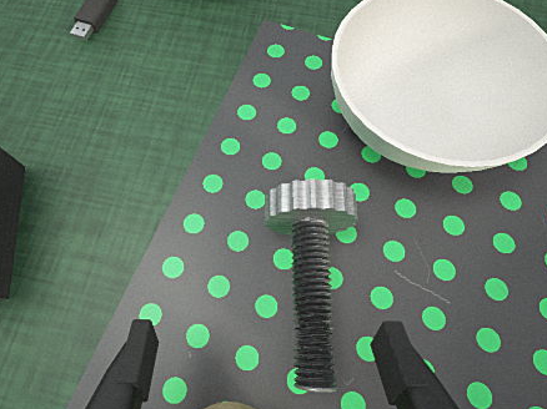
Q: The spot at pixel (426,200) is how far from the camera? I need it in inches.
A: 8.5 inches.
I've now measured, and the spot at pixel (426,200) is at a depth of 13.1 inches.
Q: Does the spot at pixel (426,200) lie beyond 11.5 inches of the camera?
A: Yes.
